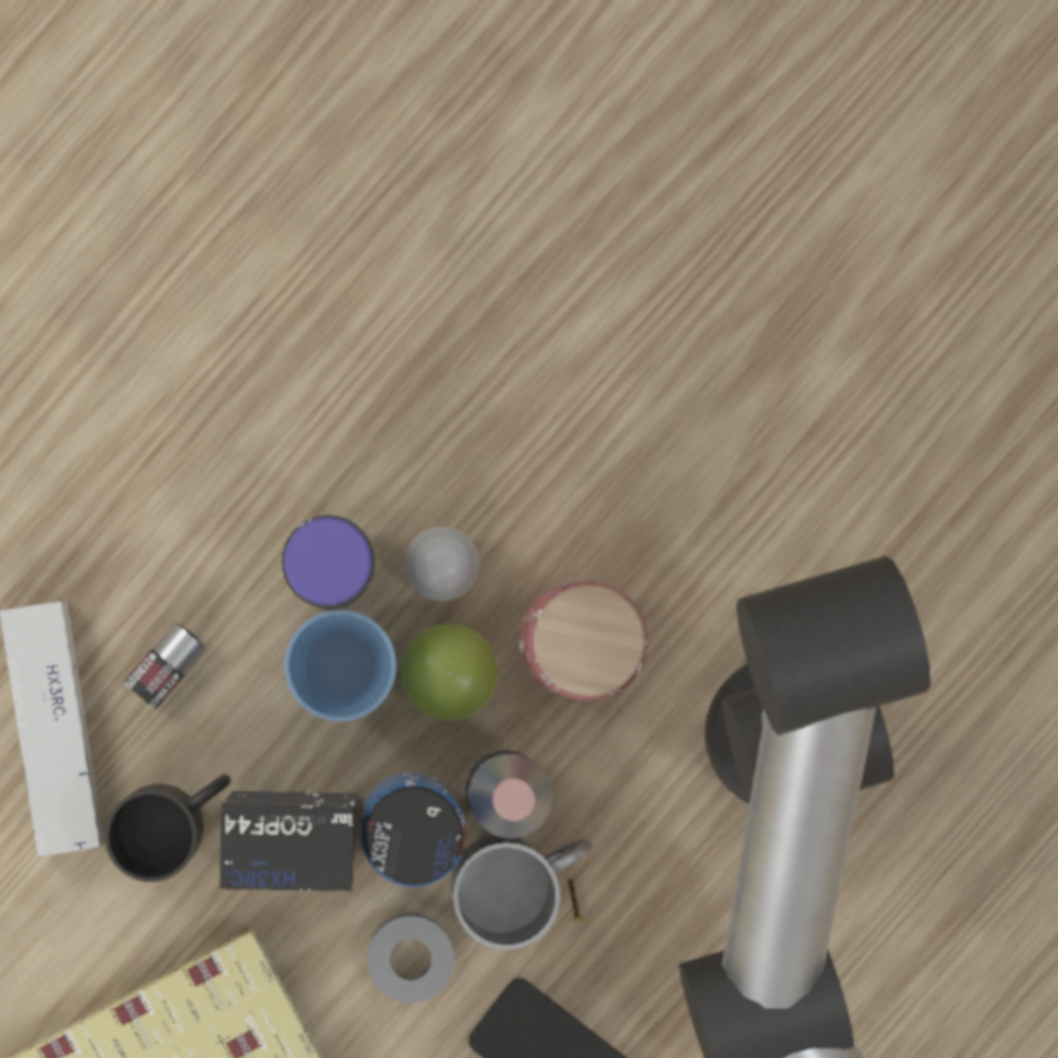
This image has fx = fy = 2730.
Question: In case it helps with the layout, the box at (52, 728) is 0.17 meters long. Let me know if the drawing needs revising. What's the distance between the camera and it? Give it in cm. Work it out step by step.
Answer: Physical span = 17.0 cm (given)
Opposite edges: (33, 605), (71, 849)
Span in the image = √((71 − 33)² + (849 − 605)²) = 247 px
Depth = focal length × physical span ÷ span in the image = 2730 × 17.0 ÷ 247 = 187.9 cm
